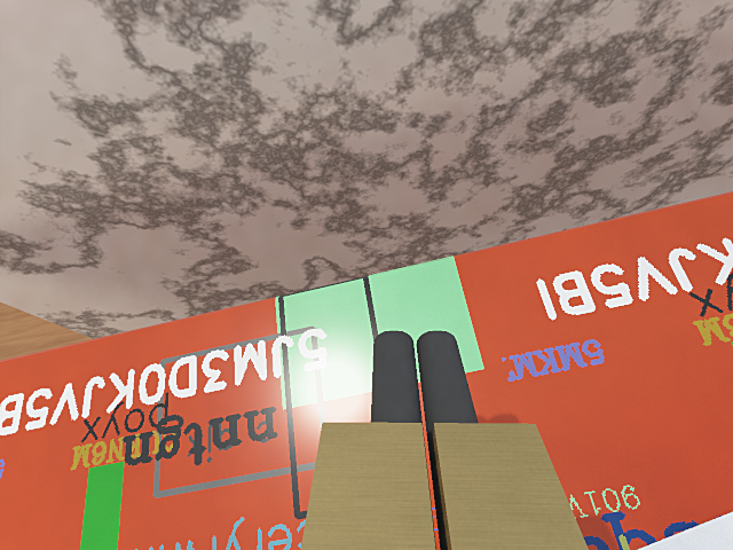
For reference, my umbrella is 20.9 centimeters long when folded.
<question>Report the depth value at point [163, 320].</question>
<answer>82.1 centimeters</answer>
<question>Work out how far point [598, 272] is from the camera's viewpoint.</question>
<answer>22.3 centimeters</answer>
